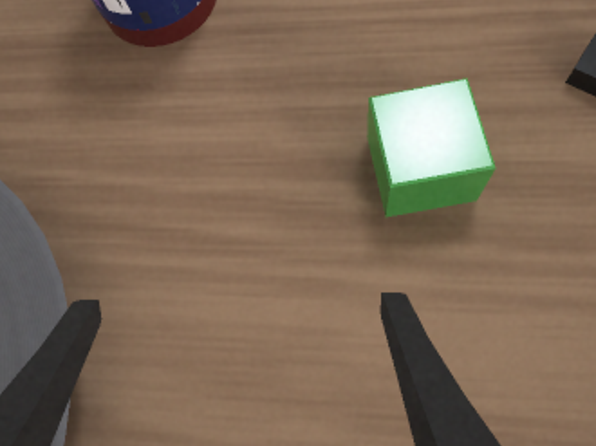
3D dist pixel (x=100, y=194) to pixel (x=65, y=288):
2 inches
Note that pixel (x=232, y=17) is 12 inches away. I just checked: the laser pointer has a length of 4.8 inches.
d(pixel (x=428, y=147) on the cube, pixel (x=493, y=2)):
4 inches
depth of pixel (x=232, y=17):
12 inches
